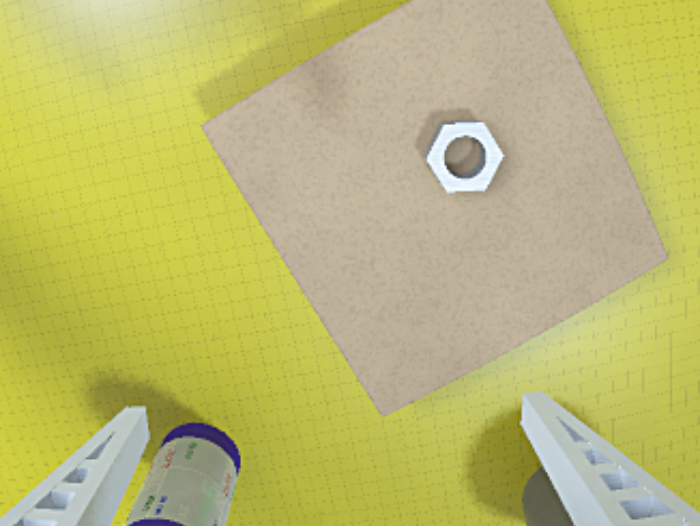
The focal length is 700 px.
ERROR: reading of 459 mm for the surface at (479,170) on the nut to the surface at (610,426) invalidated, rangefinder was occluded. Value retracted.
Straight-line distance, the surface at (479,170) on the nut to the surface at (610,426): 178 mm.
